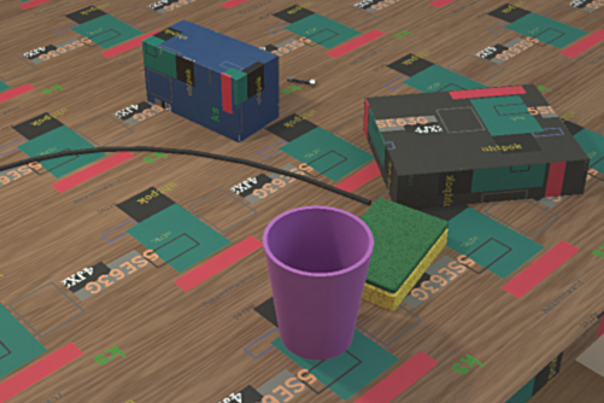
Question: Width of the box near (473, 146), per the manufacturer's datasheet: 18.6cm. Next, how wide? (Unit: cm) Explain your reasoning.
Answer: True span ≈ 18.6 cm (as stated)
Answer: 18.6 cm
